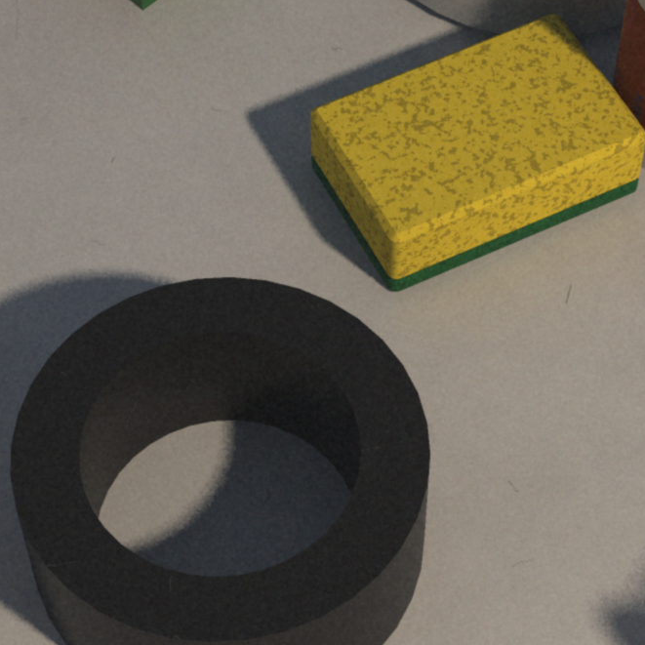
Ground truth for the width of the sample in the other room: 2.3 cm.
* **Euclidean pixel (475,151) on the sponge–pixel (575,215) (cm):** 4.2
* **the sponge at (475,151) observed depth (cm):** 65.5
